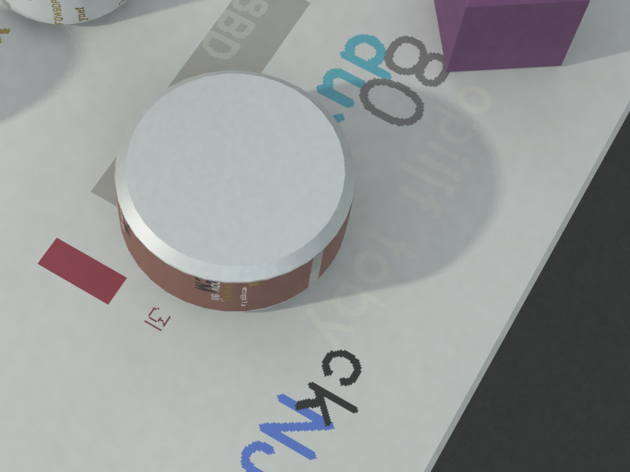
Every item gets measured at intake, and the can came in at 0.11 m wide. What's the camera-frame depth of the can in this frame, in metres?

roughly 0.614 m

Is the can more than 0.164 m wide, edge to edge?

no

